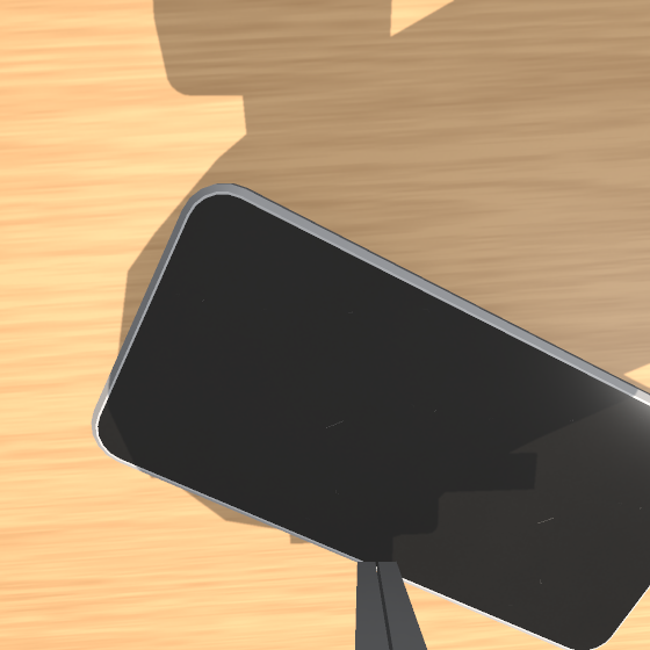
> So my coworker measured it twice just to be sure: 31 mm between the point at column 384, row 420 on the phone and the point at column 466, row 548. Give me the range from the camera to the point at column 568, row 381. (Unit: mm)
102
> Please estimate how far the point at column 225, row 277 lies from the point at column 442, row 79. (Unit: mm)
48
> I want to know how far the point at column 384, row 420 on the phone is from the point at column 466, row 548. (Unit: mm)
31
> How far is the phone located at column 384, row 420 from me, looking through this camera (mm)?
103
